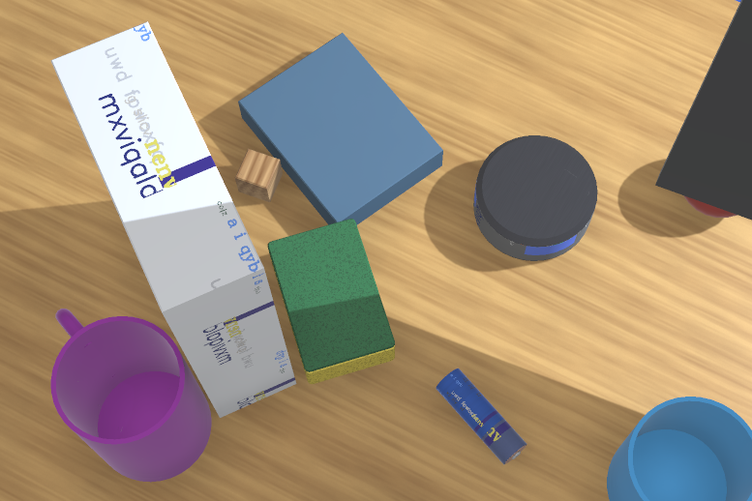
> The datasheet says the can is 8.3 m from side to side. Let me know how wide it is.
Roughly 8.3cm. The 8.3 m figure must have the wrong number or unit.
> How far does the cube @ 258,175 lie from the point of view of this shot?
roughly 85.1cm
